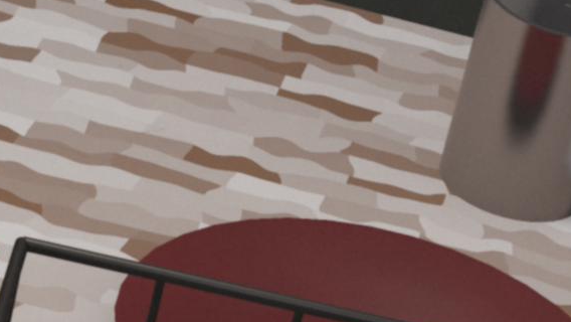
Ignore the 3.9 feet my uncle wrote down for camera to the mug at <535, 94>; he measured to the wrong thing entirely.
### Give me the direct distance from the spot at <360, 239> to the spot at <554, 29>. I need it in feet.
0.5 feet

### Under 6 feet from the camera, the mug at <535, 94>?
yes

